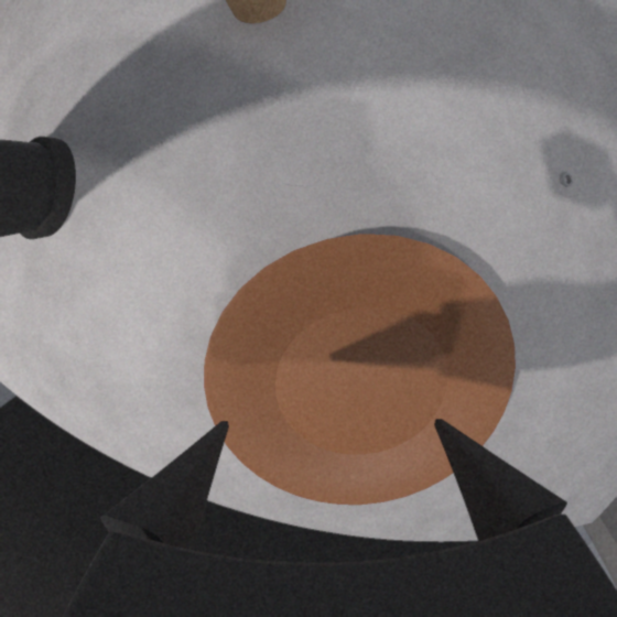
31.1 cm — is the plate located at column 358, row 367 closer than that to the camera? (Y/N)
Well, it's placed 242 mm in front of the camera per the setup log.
Y

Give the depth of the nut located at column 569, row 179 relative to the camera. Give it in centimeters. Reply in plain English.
That's 17.8 cm.

